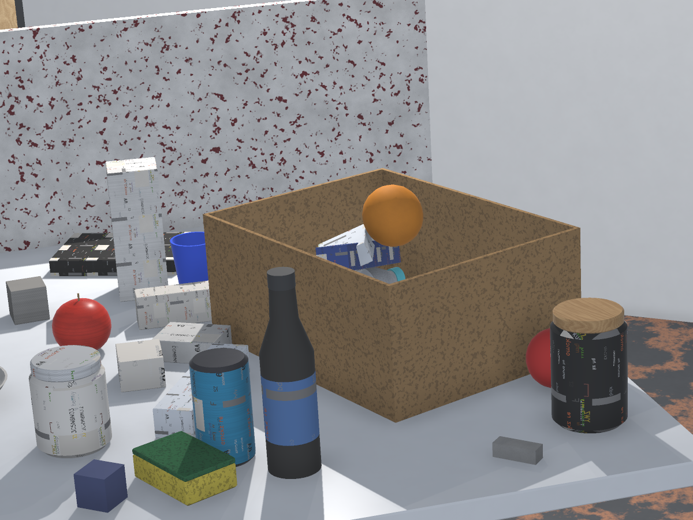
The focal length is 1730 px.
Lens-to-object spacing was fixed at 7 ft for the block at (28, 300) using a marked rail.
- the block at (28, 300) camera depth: 7 ft
